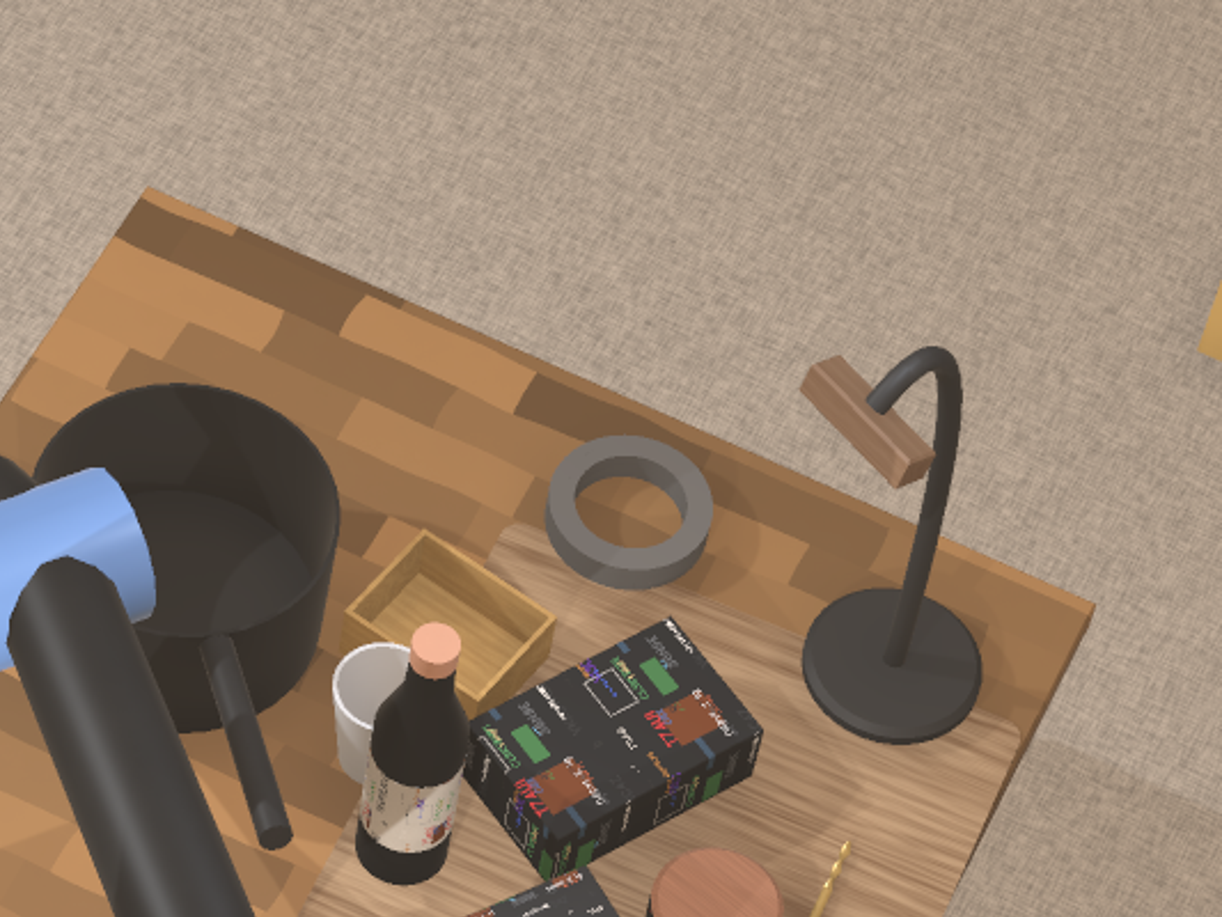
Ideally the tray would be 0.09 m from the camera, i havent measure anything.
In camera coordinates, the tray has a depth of 3.62 m.
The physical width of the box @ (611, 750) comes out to 0.11 m.
